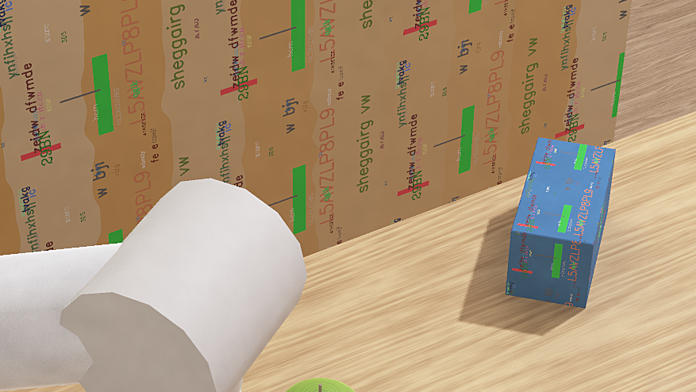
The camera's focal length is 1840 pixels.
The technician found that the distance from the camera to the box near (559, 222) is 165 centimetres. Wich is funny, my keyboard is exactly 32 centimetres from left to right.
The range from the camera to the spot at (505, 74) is 224 centimetres.
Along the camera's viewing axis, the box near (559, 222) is 165 centimetres out.
